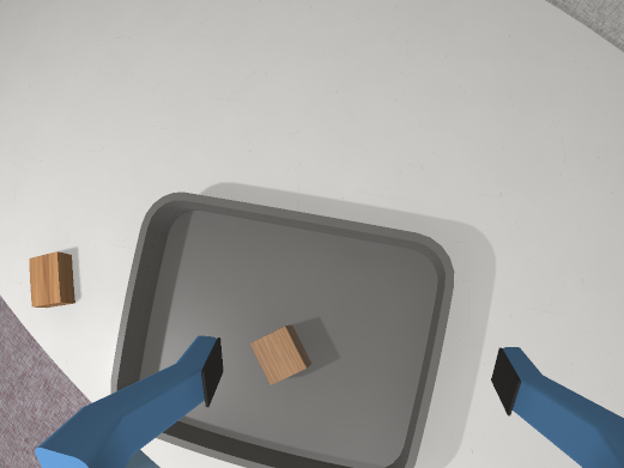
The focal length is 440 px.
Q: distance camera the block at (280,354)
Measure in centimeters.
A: Roughly 34.5 cm.
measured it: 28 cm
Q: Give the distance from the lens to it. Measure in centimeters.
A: 28 cm, as you mentioned.
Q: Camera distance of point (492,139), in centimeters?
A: The camera is 31.3 cm from point (492,139).
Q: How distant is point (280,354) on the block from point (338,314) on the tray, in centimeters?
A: Straight line: 5.2 cm.
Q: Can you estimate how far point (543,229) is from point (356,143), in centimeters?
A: It comes to 15.7 cm.
